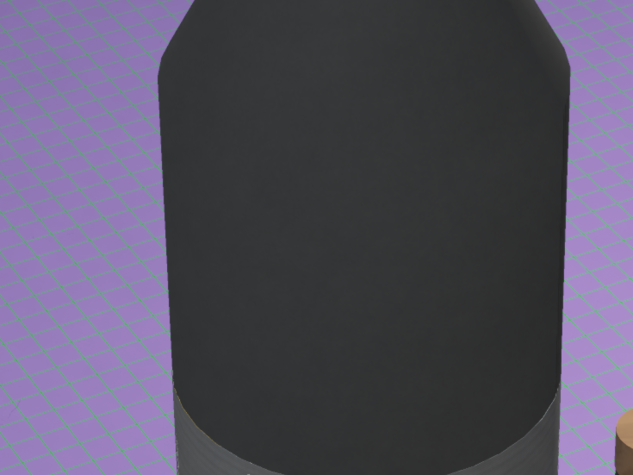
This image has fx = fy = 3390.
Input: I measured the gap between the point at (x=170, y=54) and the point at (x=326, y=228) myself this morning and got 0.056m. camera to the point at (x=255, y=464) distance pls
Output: 0.743m.
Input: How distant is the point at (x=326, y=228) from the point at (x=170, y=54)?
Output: 0.056m.
